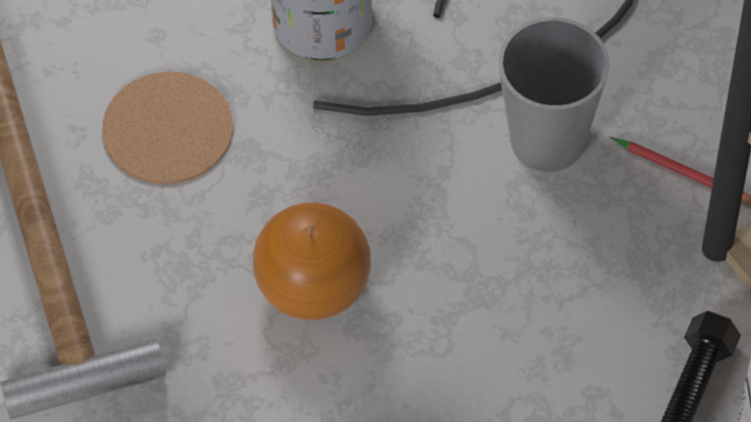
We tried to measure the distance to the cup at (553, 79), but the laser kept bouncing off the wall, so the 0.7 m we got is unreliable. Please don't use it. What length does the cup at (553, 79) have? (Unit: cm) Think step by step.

Distance from the camera ~ 212.9 cm
Opposite edges: (553, 18), (553, 171)
Size in pixels = 171 - 18 = 153 px
Focal length ~ 3010 px
Physical size = distance from the camera * size in pixels / focal length = 212.9 * 153 / 3010 = 10.8 cm
